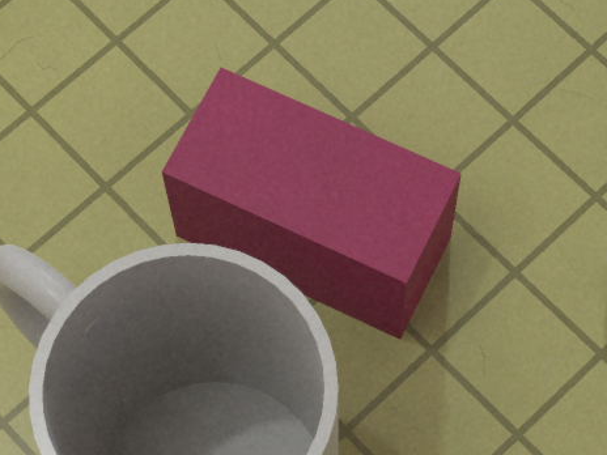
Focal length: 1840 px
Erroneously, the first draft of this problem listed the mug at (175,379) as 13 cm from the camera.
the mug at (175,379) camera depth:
51 cm
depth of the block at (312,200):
49 cm
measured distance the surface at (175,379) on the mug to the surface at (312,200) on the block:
7 cm
